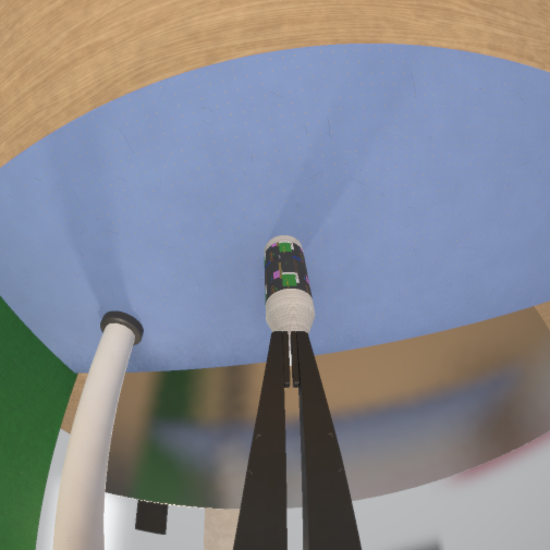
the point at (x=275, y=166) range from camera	33.3 cm
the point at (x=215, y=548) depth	161.6 cm
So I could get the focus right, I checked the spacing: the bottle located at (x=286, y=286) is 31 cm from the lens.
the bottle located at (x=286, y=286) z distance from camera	31 cm
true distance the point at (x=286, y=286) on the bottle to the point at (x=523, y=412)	79.7 cm
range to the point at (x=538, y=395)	53.9 cm
